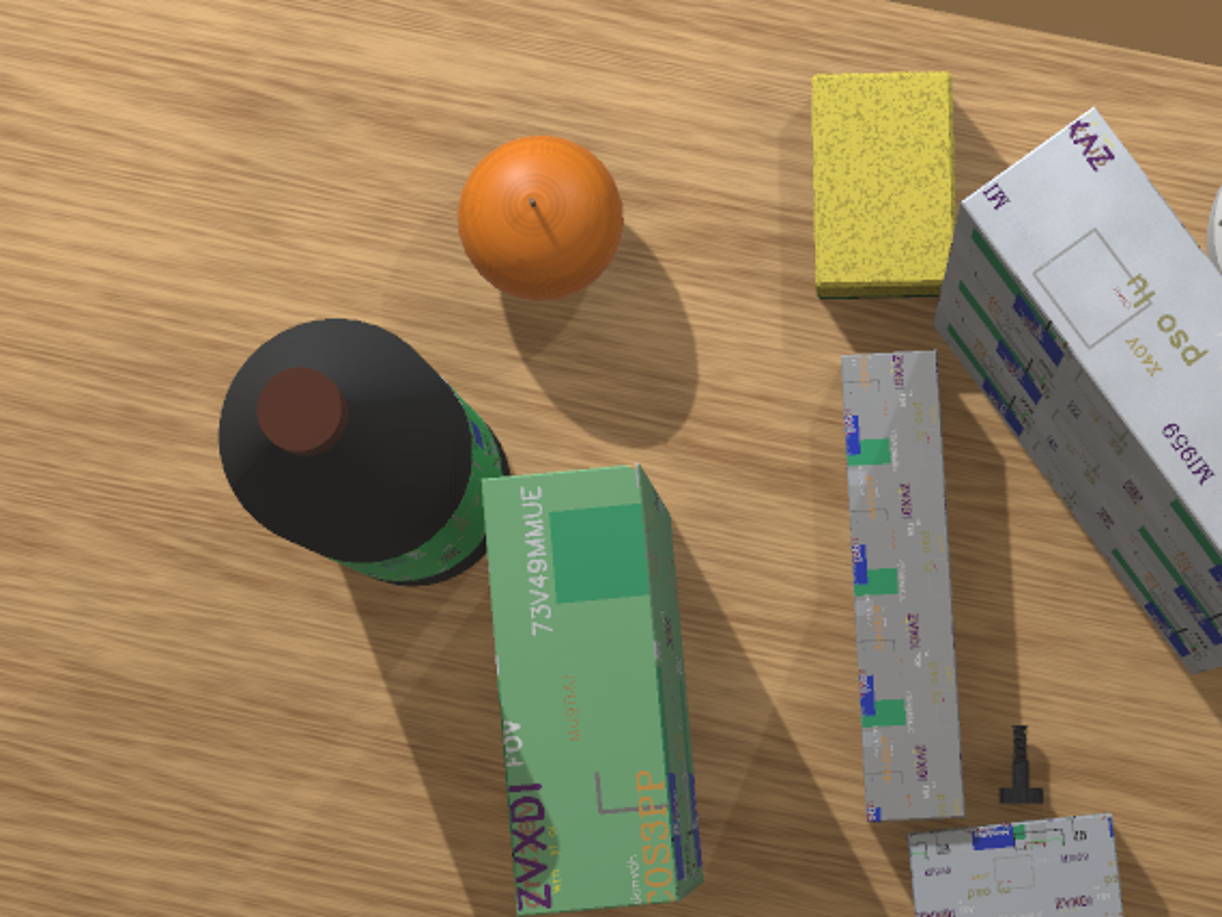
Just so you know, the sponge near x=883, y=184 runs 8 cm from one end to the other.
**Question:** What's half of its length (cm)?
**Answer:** Going by the figure you gave, it's 4 cm.

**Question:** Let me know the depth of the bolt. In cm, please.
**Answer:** The camera is 112 cm from the bolt.

